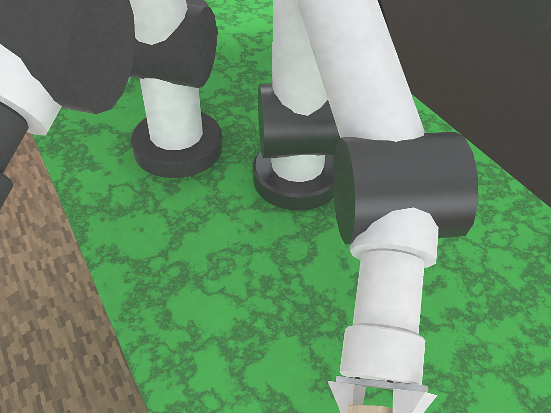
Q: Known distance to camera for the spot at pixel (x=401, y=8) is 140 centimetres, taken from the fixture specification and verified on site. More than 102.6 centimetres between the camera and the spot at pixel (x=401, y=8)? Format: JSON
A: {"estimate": true}
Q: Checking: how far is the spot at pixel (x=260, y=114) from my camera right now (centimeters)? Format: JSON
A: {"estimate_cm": 81.4}
